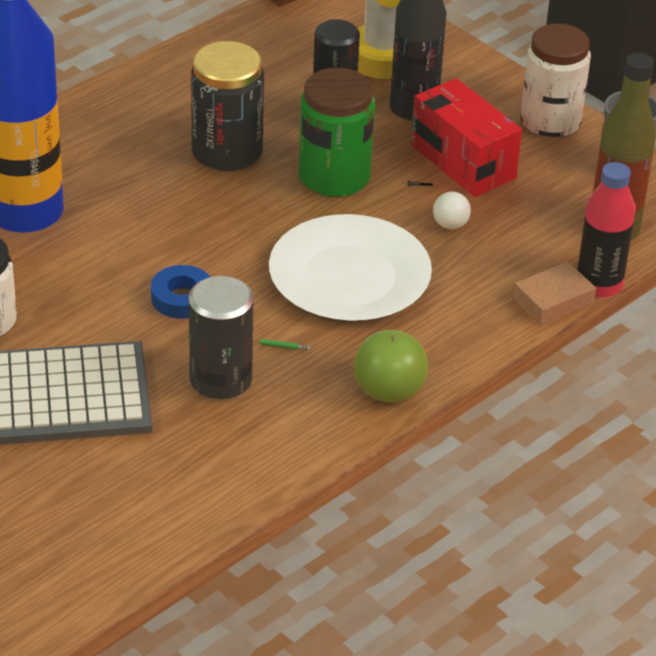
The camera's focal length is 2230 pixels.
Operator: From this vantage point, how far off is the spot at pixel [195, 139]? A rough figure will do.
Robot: 2.6 meters
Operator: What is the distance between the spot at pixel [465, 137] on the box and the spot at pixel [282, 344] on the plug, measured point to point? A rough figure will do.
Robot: 0.4 meters
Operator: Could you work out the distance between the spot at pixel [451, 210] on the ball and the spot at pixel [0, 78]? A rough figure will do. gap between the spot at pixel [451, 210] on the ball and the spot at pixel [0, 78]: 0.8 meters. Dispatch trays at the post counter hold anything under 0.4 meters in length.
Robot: 0.8 meters
